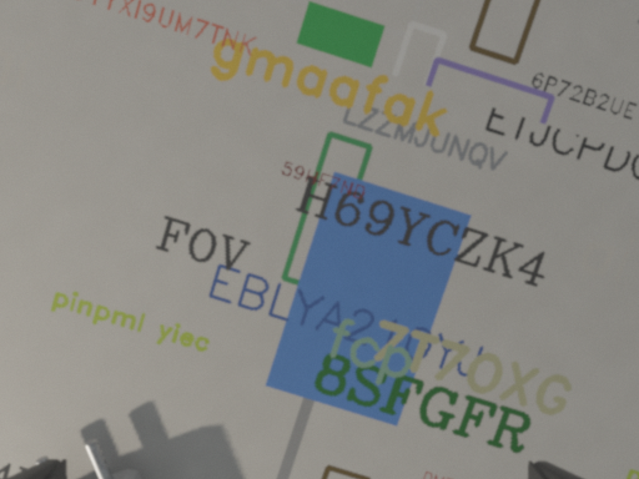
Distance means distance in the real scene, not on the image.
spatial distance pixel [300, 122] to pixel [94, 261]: 0.088 meters.
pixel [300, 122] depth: 0.199 meters.
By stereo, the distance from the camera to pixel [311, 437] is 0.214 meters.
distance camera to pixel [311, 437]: 0.214 meters.
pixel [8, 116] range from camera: 0.196 meters.
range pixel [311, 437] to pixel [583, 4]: 0.179 meters.
